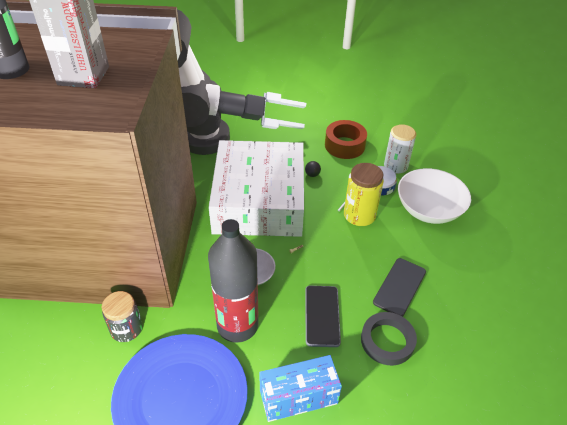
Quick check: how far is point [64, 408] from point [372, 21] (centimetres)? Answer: 168.4 cm
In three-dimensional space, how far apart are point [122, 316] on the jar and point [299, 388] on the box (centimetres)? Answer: 36.5 cm
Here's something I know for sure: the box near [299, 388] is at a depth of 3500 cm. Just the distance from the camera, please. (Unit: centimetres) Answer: Roughly 97.3 cm. The 3500 cm figure must have the wrong number or unit.
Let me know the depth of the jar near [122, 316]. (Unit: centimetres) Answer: 104.9 cm
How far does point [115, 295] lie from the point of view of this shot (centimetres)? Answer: 107.7 cm
